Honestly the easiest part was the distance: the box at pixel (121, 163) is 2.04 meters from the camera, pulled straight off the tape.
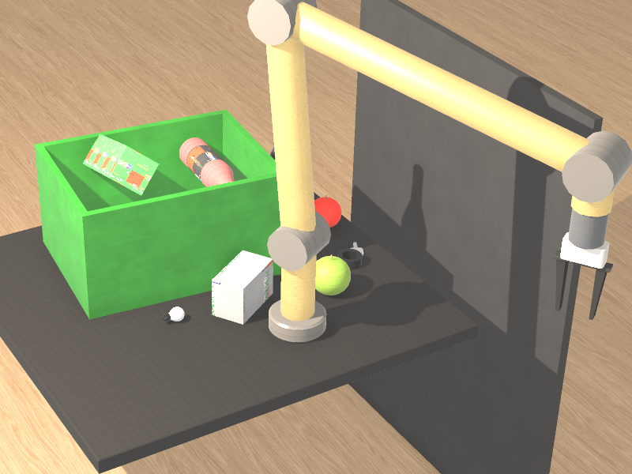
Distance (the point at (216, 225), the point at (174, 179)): 0.24 meters
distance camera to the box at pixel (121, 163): 2.04 meters
